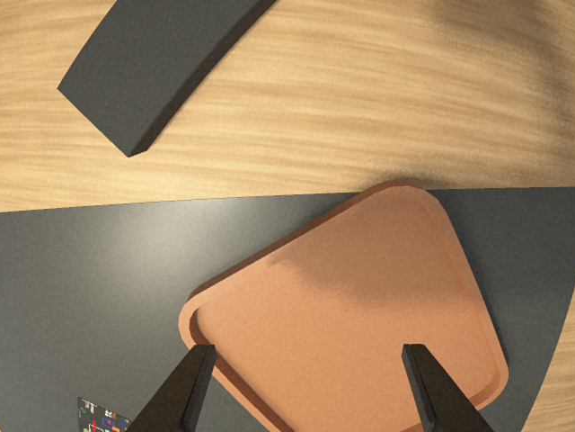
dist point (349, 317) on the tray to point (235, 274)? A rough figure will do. 8cm
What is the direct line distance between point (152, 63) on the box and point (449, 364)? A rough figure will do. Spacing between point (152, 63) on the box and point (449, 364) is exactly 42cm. 42cm
